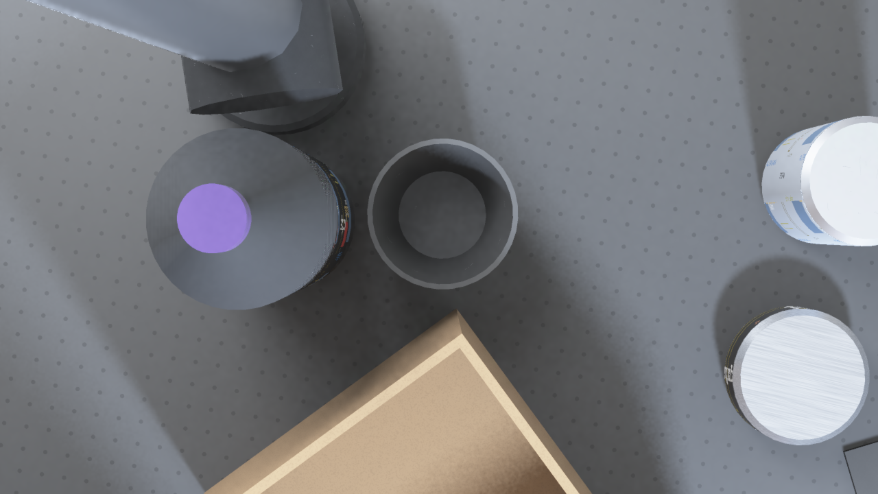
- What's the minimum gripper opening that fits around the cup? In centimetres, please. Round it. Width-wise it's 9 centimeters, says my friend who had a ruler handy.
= 9
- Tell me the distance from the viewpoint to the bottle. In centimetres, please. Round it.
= 65
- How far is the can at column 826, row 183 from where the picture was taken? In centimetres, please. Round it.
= 86
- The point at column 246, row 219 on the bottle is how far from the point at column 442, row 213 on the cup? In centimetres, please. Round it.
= 33
